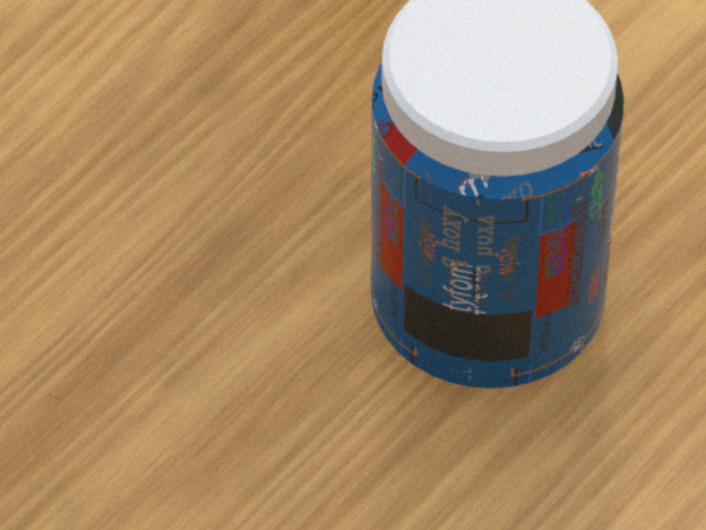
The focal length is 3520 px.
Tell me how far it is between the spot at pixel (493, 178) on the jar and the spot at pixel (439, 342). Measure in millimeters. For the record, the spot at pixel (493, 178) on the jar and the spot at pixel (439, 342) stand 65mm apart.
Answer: It comes to 65mm.
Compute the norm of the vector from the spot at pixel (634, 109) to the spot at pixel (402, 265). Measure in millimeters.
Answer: I get 110mm.
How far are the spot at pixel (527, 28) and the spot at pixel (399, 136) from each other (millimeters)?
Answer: Straight line: 38mm.
